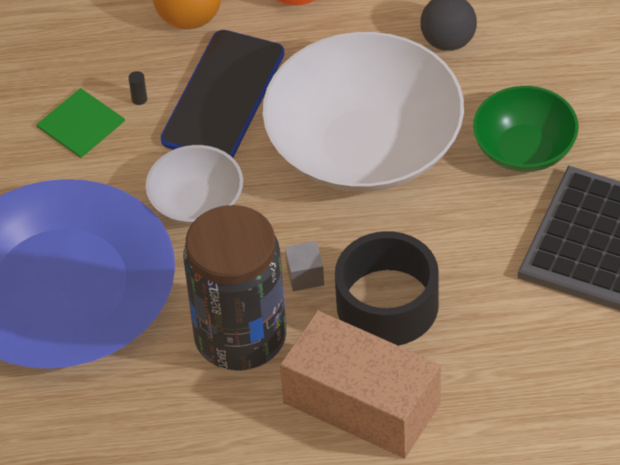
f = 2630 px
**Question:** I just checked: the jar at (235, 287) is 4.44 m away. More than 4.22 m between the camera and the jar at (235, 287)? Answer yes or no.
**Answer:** Yes

